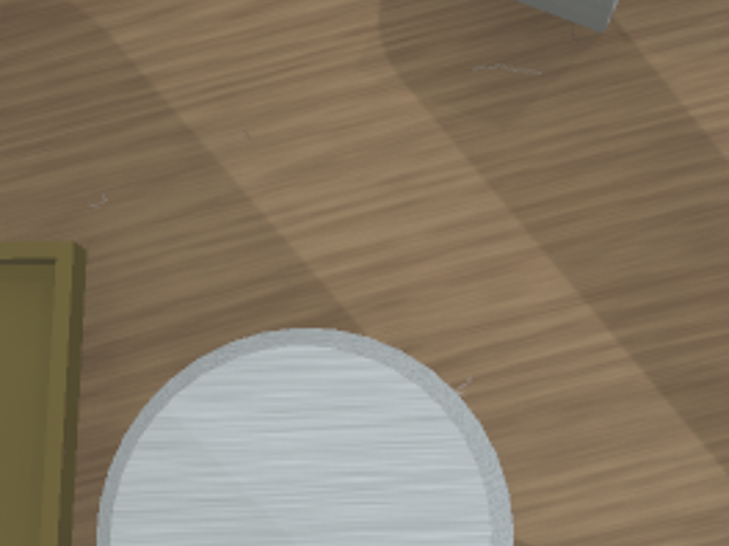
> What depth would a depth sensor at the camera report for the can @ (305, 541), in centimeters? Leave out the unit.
15.9
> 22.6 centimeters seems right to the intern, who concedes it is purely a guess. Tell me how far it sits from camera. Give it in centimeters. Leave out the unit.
15.9
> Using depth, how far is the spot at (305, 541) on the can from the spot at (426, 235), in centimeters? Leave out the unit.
14.1
